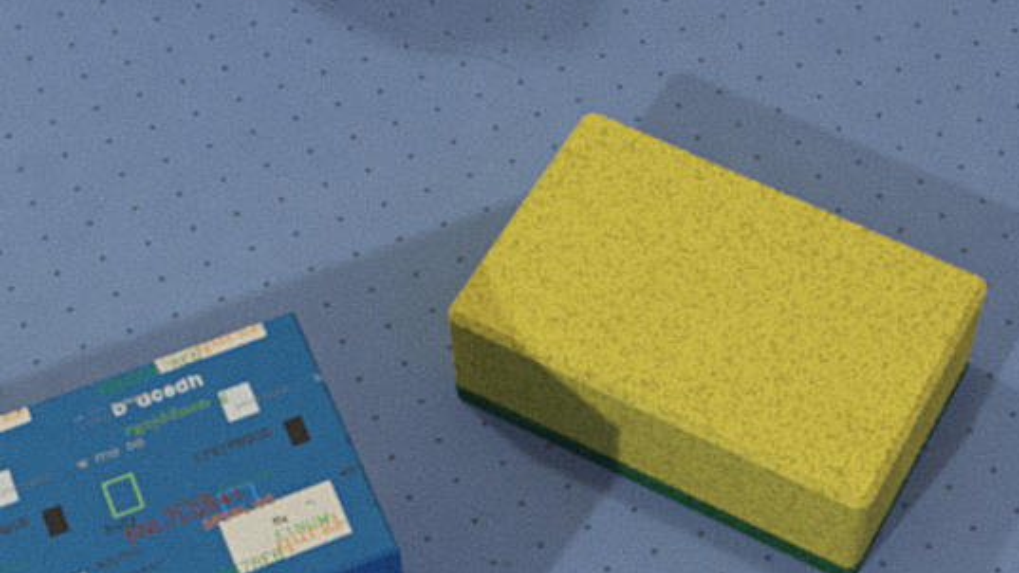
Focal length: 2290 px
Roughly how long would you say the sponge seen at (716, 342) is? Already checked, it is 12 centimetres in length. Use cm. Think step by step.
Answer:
True size = 12.0 cm (your figure)
No estimate is needed, so the answer is 12.0 cm.
